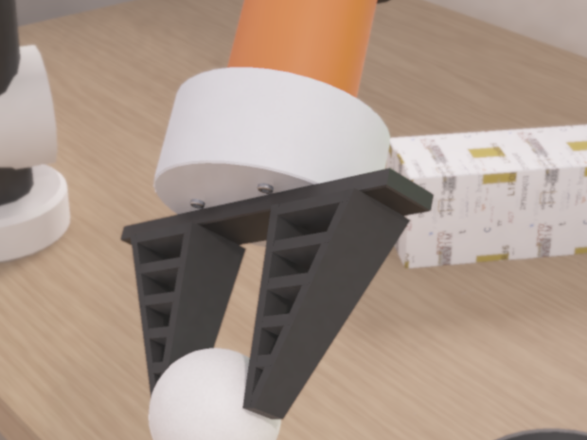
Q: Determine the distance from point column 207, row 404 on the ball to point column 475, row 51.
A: 94.8 cm
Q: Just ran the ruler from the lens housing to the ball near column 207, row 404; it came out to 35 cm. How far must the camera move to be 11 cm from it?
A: 24 cm
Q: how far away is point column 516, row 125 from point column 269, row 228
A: 75.6 cm
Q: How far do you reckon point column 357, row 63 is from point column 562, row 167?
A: 47.6 cm
